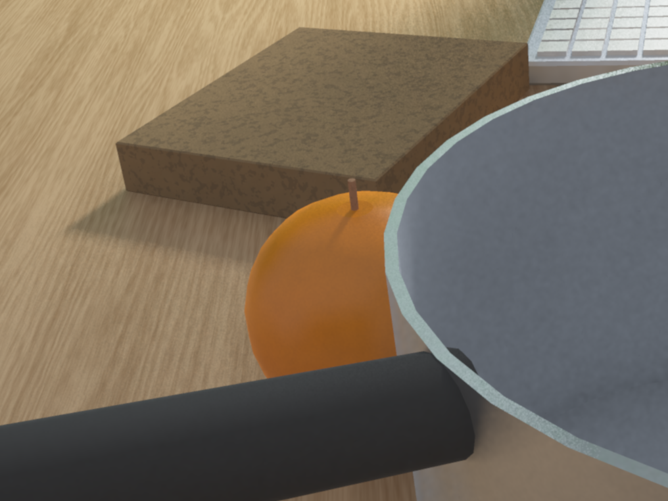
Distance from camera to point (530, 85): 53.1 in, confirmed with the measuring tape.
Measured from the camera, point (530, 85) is 53.1 in away.
